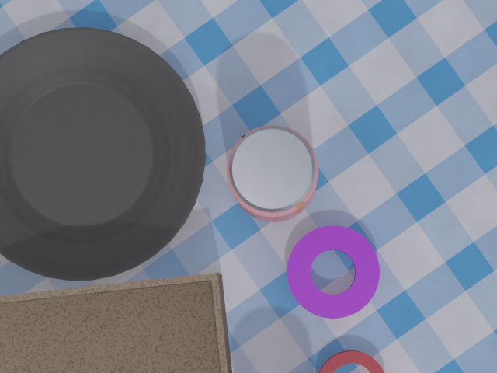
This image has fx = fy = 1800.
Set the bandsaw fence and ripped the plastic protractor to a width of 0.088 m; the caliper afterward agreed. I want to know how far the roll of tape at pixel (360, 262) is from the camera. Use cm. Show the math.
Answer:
Real size ≈ 6.5 cm
Opposite edges: (286, 271), (379, 271)
Size in the image = 379 - 286 = 93 px
Depth = focal length · real size / size in the image = 1800 · 6.5 / 93 = 125.8 cm
